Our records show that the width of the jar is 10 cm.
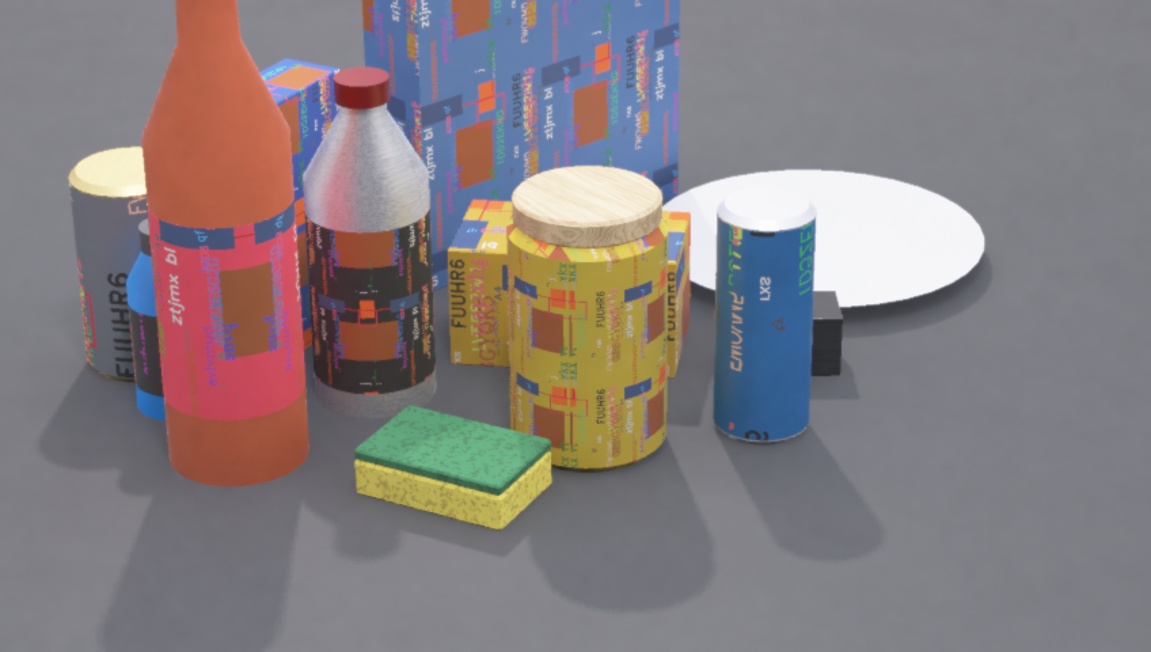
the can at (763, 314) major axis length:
17 cm
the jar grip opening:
10 cm
